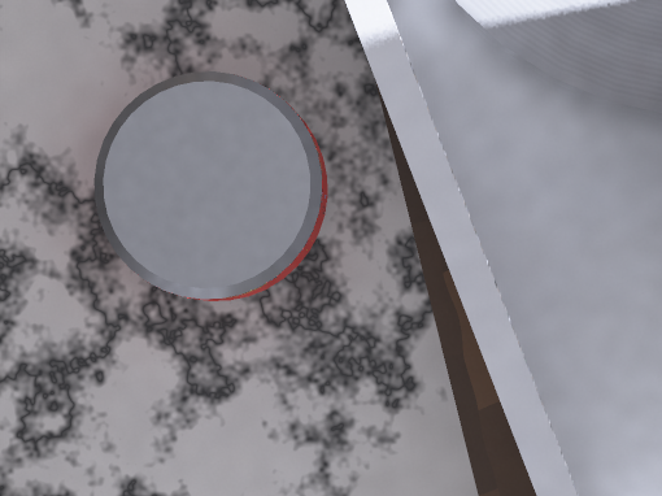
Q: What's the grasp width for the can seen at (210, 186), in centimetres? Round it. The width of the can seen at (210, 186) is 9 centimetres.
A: 9 centimetres
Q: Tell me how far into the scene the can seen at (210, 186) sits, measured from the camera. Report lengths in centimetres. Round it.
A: 110 centimetres
